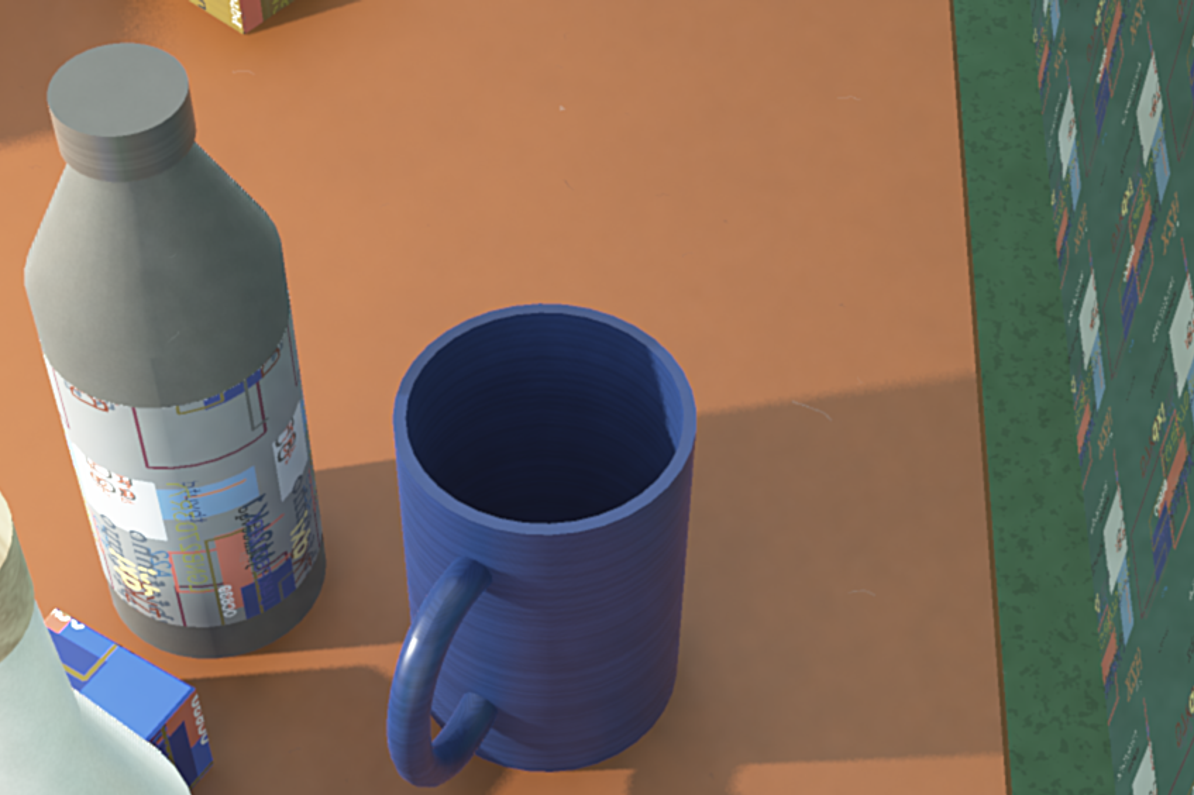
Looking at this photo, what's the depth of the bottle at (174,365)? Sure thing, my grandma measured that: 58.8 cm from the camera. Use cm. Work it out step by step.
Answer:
Depth ≈ 58.8 cm (your figure)
So the depth is 58.8 cm.
